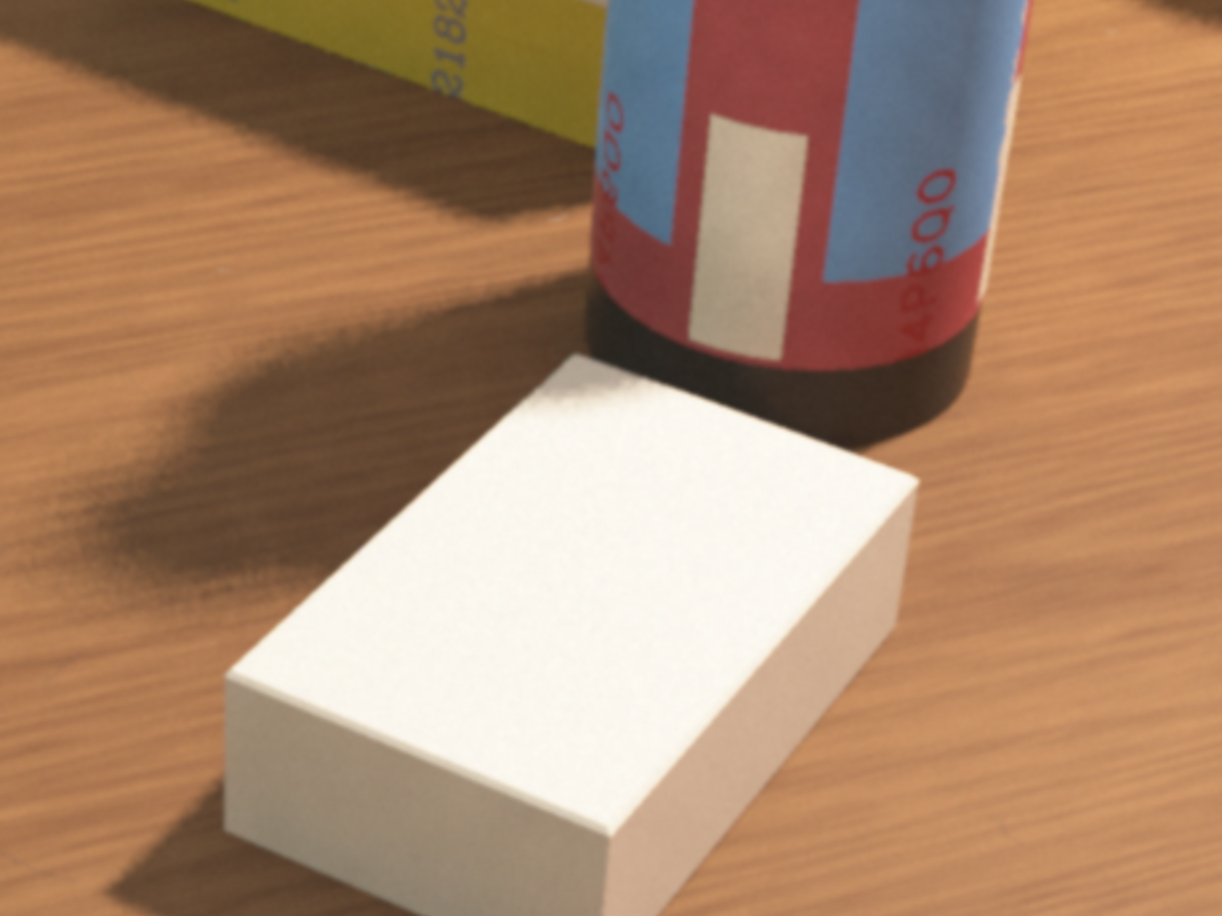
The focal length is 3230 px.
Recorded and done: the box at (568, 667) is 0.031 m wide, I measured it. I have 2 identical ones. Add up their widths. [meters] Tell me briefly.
Going by the figure you gave, it's 0.062 m.
